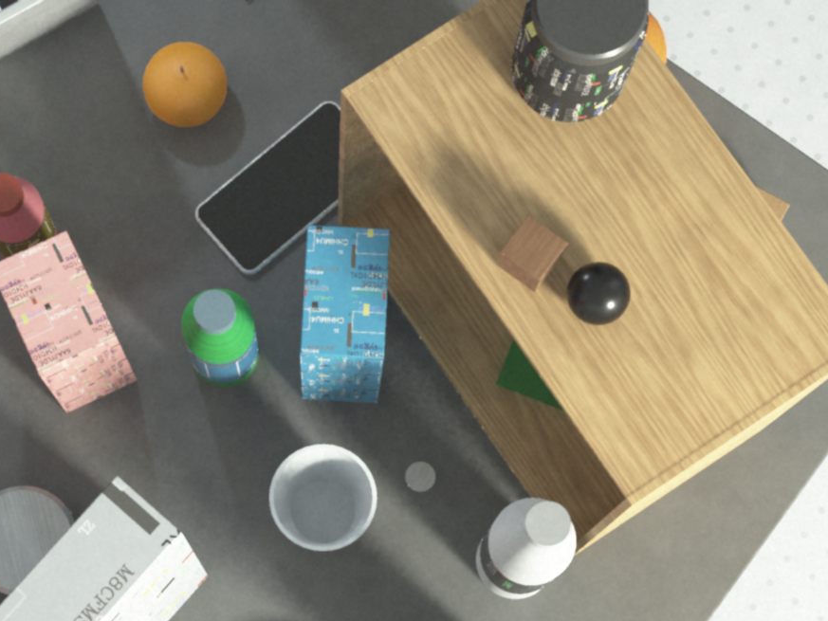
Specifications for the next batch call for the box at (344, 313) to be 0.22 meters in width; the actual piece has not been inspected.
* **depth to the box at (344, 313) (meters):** 1.38
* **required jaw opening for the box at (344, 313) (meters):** 0.06
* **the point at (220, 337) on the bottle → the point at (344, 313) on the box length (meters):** 0.1
